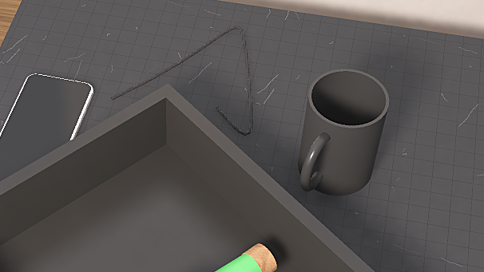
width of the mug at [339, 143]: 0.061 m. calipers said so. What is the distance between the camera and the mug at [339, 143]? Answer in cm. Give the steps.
Physical span ≈ 6.1 cm (as stated)
Edge pixels: (303, 126), (380, 138)
Span in pixels = √((380 − 303)² + (138 − 126)²) = 78 px
Focal length ≈ 1000 px
Distance from the camera = focal length × physical span ÷ span in pixels = 1000 × 6.1 ÷ 78 = 78.2 cm
